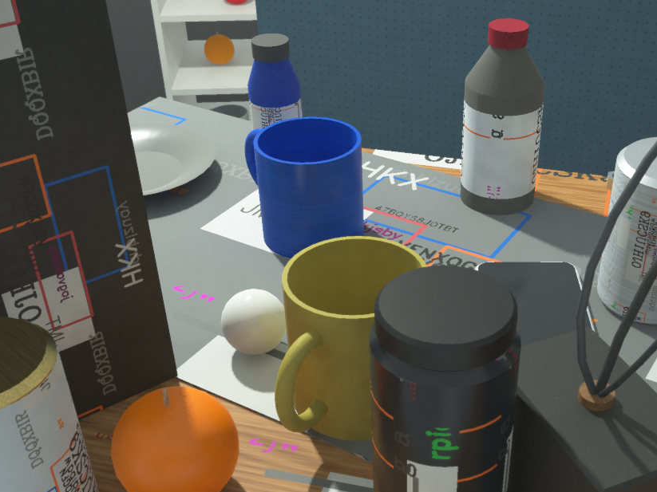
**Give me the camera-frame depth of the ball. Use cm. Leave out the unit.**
57.9

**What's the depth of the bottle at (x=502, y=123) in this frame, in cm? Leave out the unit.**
70.5

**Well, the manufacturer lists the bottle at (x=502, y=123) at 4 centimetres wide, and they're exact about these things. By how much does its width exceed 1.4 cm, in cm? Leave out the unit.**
2.6

